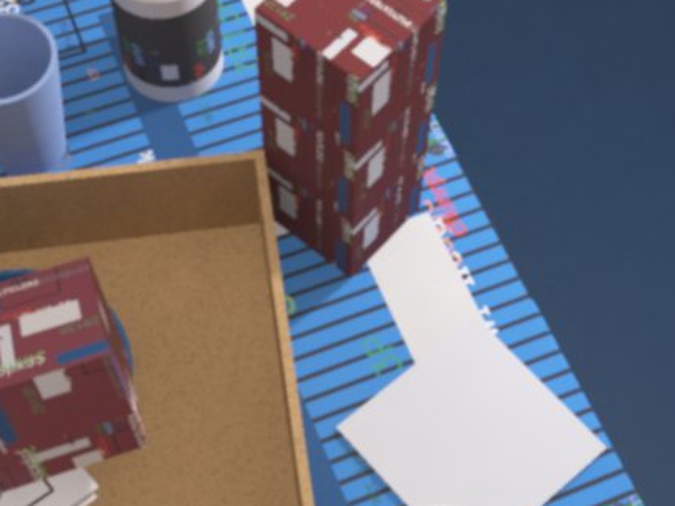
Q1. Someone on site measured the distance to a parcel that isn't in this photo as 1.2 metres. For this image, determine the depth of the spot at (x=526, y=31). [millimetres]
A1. 2068

